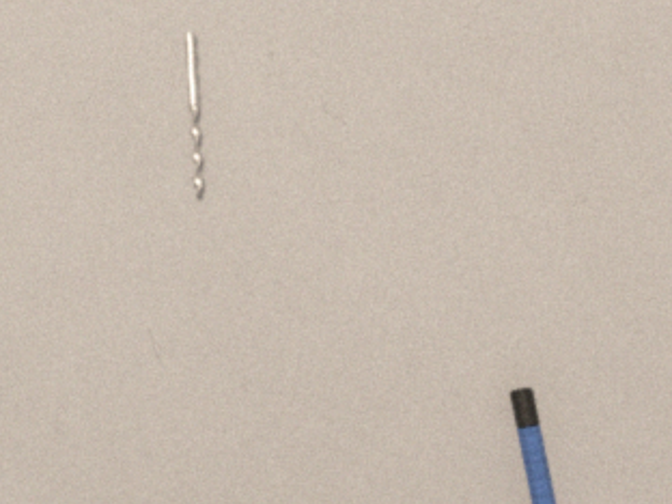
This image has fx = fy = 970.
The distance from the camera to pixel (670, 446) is 348 mm.
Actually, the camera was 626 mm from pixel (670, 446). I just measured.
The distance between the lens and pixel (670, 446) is 626 mm.
